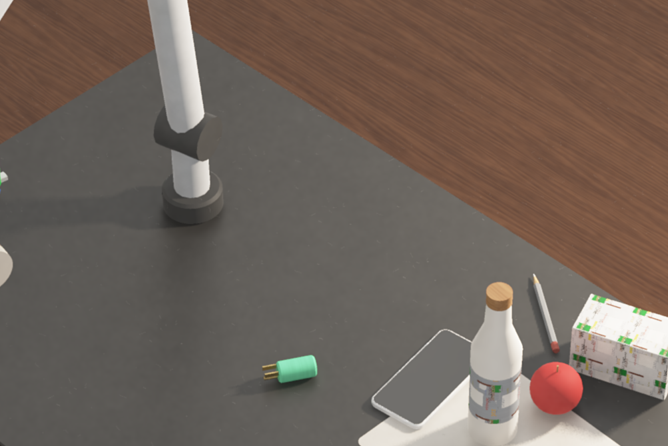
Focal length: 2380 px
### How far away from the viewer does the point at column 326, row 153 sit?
10.6 ft

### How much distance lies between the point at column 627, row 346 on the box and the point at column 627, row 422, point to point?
0.3 ft

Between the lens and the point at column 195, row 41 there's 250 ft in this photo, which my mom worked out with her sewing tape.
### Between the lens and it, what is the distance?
Roughly 11.2 ft. The 250 ft figure must have the wrong number or unit.

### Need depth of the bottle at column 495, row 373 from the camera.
9.1 ft

